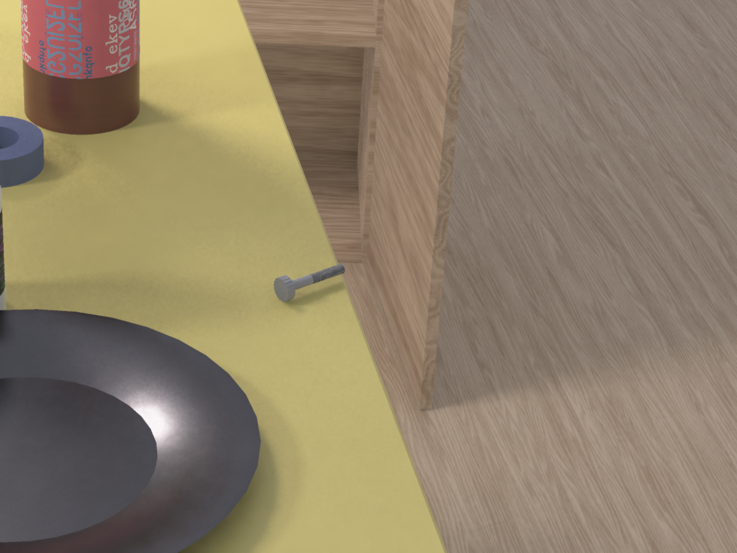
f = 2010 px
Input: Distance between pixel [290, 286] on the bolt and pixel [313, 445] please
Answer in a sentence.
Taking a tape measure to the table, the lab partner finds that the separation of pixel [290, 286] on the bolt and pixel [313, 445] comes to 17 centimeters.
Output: The 3D distance between pixel [290, 286] on the bolt and pixel [313, 445] comes to 17 centimeters.
